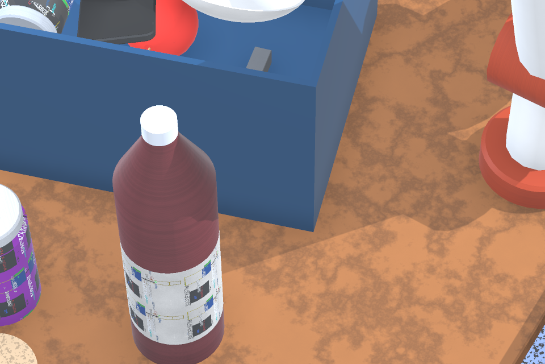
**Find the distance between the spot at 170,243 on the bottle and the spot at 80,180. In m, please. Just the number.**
0.31

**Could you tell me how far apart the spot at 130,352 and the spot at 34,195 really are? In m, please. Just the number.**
0.21

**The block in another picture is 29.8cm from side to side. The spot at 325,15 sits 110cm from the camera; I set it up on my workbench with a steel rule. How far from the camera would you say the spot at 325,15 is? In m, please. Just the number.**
1.1

